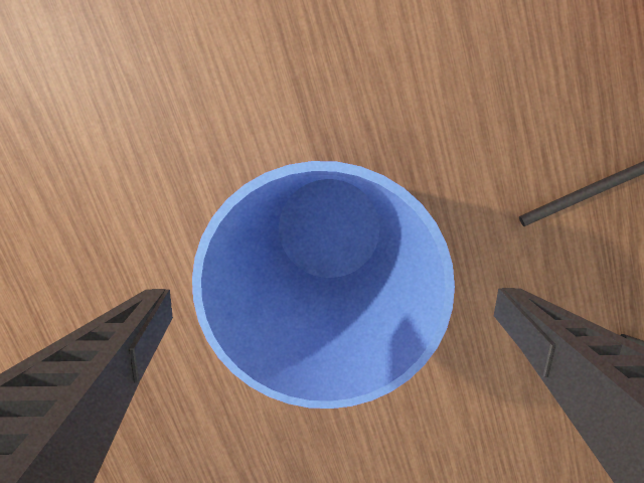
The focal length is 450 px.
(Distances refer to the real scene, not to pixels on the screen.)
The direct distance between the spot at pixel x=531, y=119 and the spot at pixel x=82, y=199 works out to 24.2 centimeters.
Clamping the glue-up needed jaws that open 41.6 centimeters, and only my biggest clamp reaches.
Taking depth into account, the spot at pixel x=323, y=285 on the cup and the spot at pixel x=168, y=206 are 9.5 centimeters apart.
